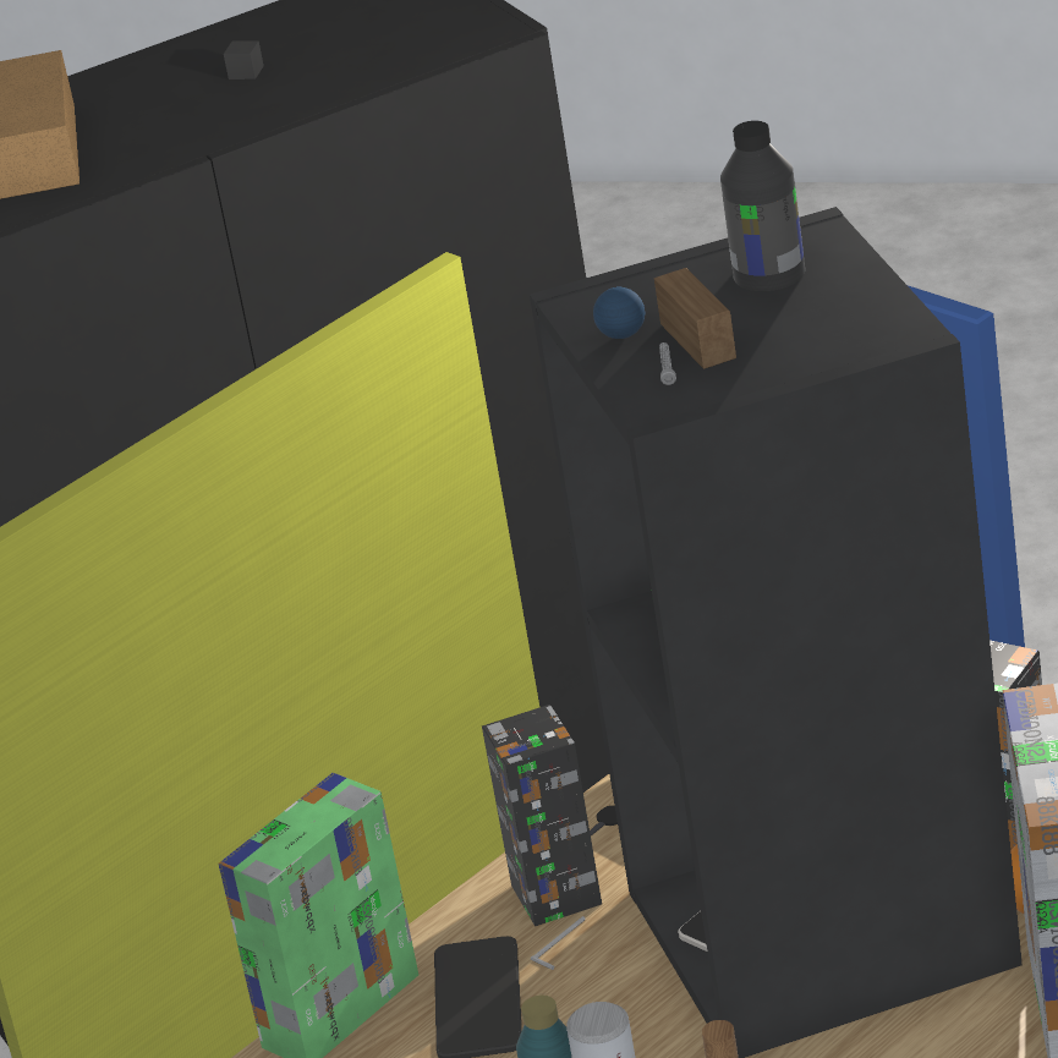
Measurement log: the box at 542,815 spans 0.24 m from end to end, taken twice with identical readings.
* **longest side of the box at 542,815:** 0.24 m.
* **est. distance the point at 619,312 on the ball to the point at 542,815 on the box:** 0.7 m.
